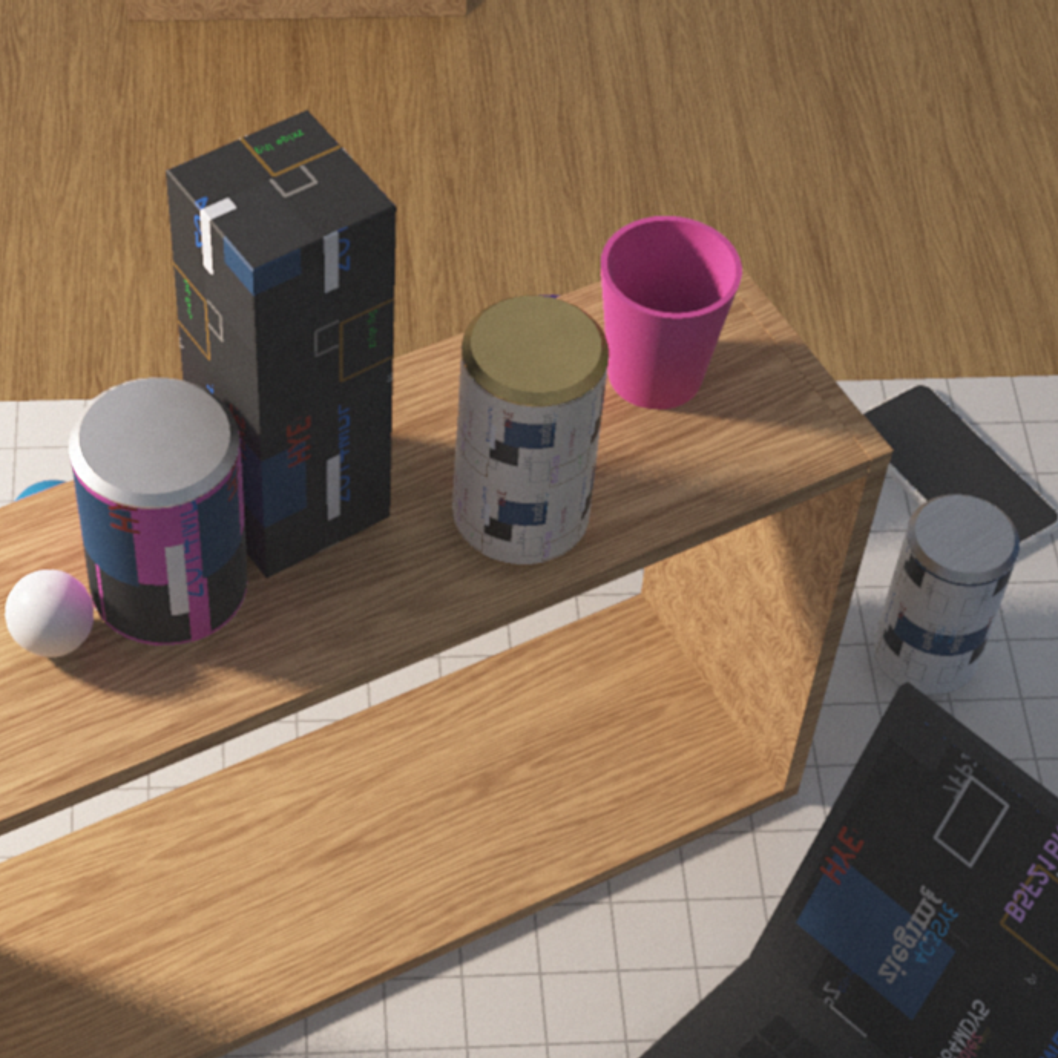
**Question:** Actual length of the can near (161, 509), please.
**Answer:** 4.9 in

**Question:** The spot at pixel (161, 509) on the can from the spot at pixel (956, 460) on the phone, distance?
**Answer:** 29 in

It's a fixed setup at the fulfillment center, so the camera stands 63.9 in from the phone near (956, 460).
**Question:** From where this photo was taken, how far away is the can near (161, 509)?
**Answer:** 41.6 in

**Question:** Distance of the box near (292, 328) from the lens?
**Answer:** 40.9 in

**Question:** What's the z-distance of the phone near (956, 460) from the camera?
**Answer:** 63.9 in

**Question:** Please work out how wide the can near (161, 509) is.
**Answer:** 2.8 in

